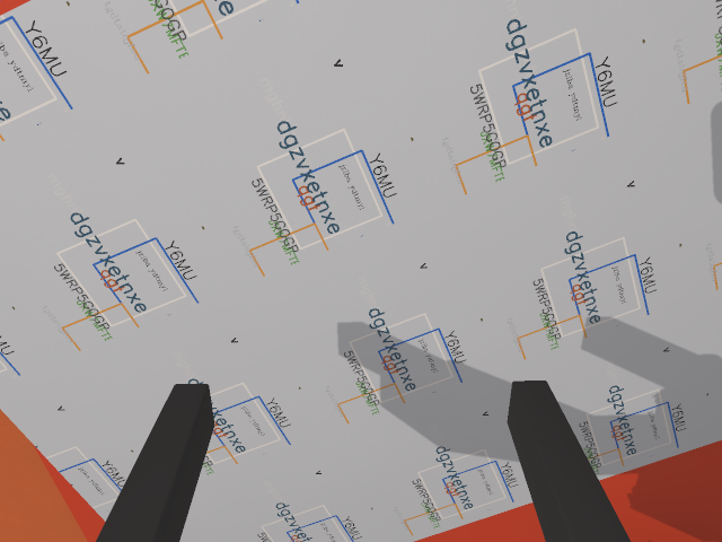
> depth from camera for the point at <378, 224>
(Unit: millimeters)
approx. 170mm
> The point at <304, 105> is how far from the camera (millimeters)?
approx. 154mm
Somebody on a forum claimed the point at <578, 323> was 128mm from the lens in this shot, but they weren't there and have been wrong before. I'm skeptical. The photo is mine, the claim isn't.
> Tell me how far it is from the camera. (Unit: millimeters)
approx. 190mm
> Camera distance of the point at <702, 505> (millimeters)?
approx. 234mm
